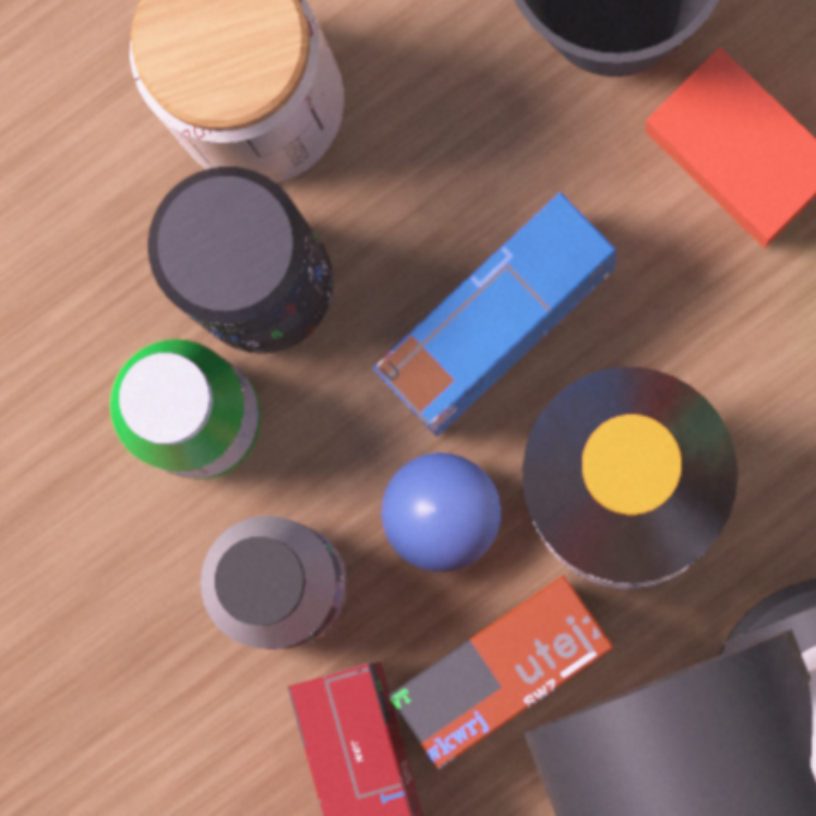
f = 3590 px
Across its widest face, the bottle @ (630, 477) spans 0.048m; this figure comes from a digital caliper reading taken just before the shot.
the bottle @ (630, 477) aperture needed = 0.048m
